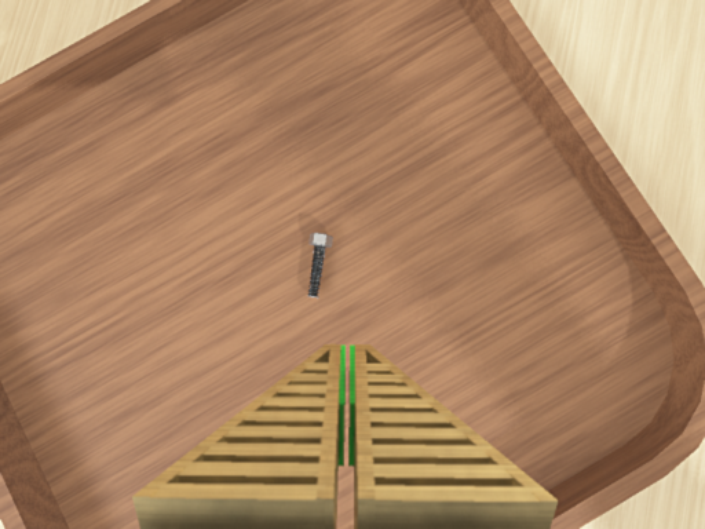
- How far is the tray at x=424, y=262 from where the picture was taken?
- 21.8 centimeters.
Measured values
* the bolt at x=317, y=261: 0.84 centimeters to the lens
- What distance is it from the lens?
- About 21.4 centimeters, going by the photo. Is 0.84 centimeters a typo?
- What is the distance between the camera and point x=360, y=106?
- 22.8 centimeters.
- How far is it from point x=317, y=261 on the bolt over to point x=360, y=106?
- 7.9 centimeters.
